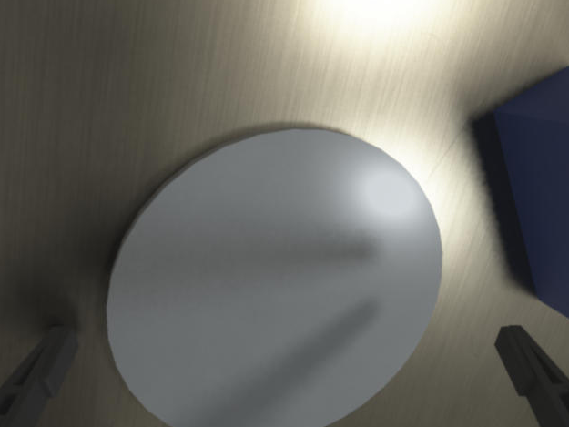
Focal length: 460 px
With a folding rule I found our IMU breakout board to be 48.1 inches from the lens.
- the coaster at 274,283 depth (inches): 5.2
